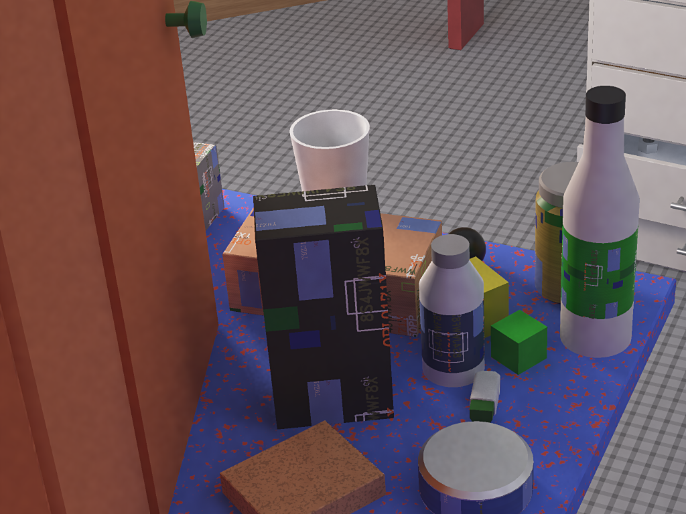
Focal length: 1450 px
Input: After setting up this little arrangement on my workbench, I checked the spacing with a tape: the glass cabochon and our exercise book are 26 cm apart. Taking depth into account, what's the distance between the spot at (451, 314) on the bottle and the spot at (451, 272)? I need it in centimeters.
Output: 3.5 cm
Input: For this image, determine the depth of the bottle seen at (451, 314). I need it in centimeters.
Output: 115.1 cm
